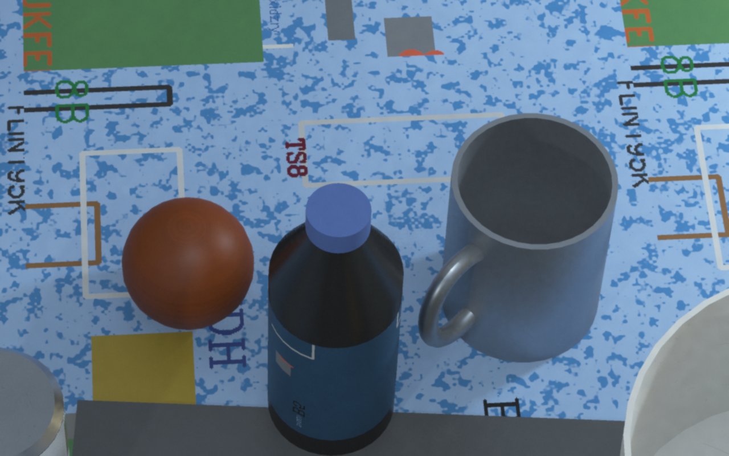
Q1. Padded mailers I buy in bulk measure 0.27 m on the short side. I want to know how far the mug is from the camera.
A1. 1.51 m.

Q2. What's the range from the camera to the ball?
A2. 1.44 m.

